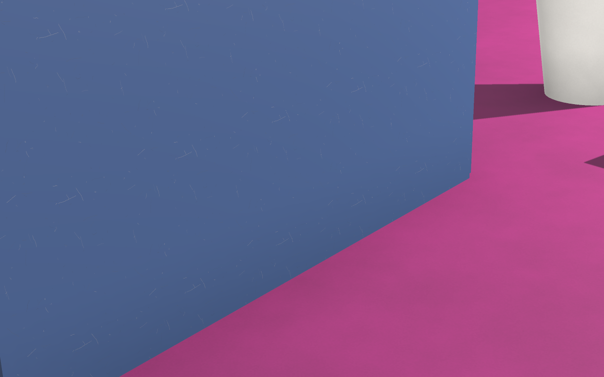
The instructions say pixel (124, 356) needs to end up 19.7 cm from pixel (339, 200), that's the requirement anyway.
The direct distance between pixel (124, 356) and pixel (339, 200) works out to 12.7 cm.
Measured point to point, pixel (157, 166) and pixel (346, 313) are 9.8 cm apart.
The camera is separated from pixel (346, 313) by 38.9 cm.
